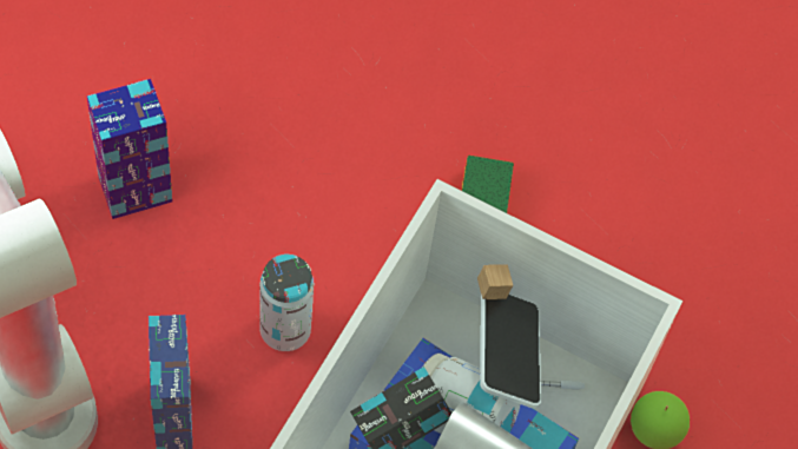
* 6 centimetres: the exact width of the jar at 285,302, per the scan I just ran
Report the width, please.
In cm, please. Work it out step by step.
True size = 6.0 cm, as given
There's nothing to calculate: the width is 6.0 cm.
